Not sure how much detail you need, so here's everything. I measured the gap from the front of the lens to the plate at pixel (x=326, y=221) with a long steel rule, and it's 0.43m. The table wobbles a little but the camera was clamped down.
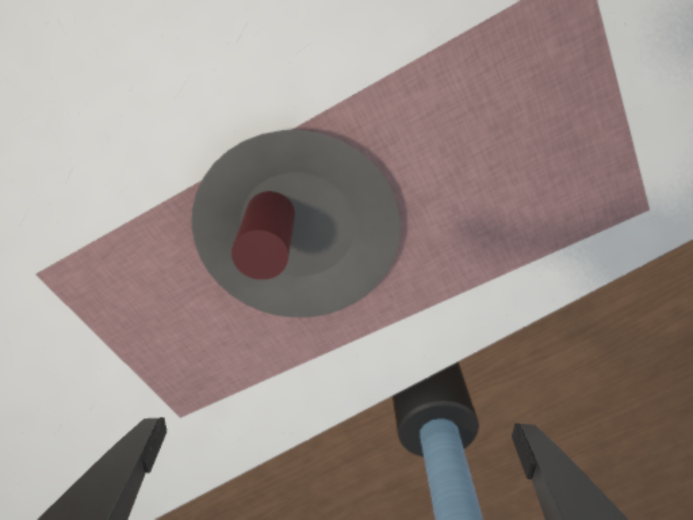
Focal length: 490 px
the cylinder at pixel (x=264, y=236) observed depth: 0.35m
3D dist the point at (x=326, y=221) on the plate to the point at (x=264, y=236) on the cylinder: 0.09m
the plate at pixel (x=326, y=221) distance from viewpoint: 0.43m
